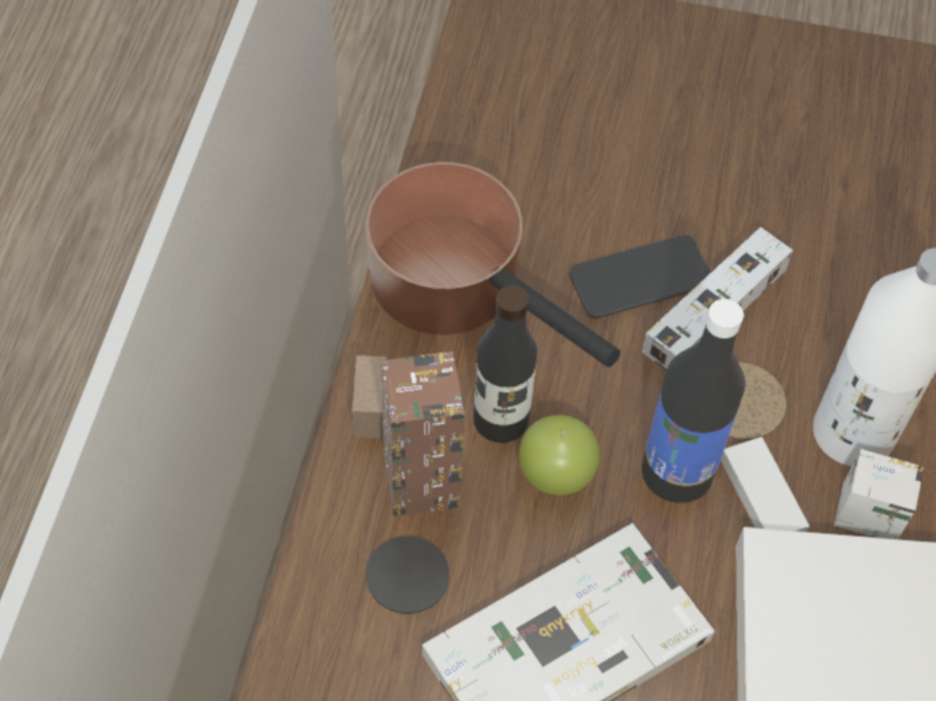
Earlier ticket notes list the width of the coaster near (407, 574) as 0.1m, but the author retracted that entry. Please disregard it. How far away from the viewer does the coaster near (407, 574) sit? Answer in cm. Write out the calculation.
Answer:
Real size ≈ 8.3 cm
Edges: (366, 574), (448, 574)
Apparent size = 448 - 366 = 82 px
Focal length ≈ 1590 px
Distance from the camera = focal length * real size / apparent size = 1590 * 8.3 / 82 = 160.9 cm
